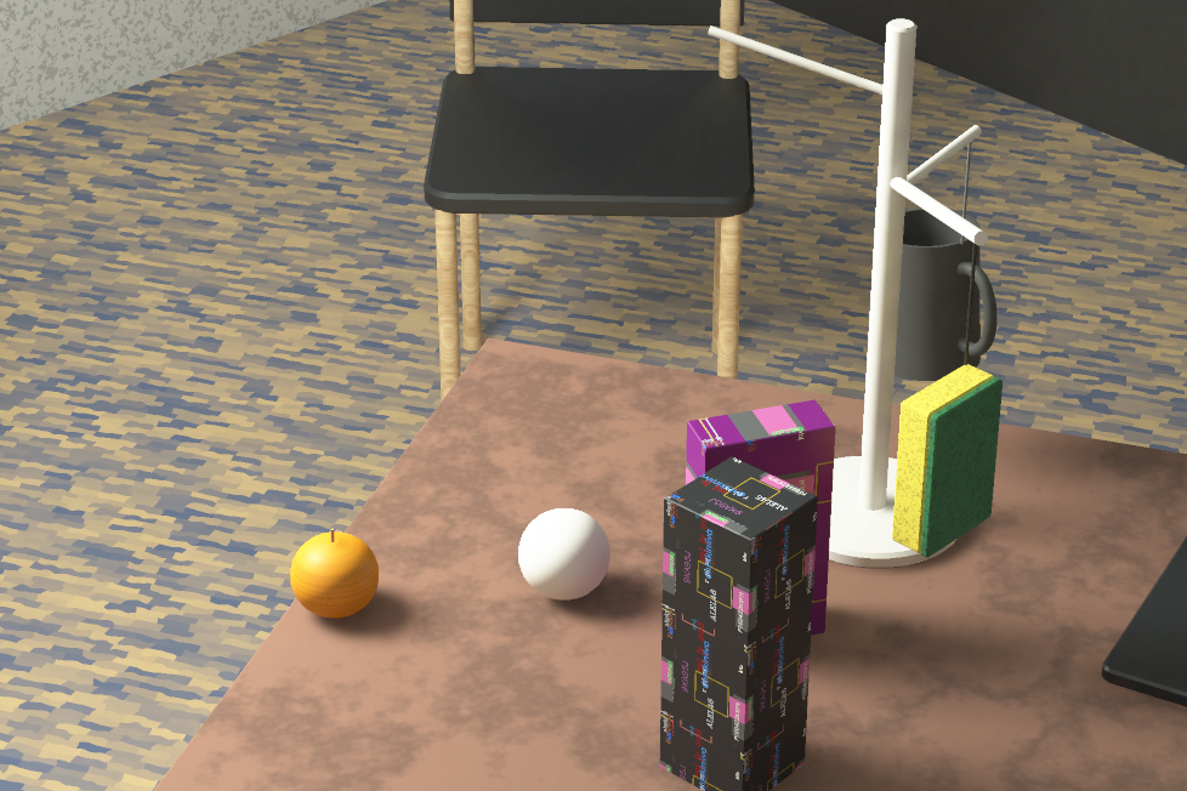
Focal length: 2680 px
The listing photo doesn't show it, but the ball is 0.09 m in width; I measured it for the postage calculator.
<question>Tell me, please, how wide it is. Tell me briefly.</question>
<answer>0.09 m wide.</answer>
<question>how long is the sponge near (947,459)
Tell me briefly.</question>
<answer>It's 0.17 m long.</answer>
